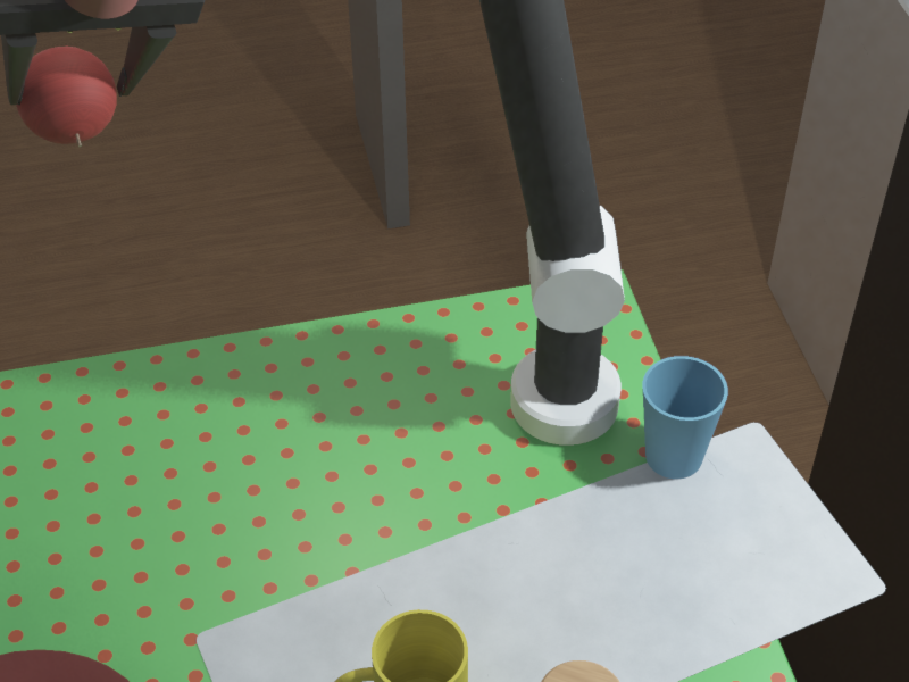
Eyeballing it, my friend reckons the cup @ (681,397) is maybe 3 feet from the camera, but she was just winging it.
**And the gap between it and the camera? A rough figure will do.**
about 5 feet

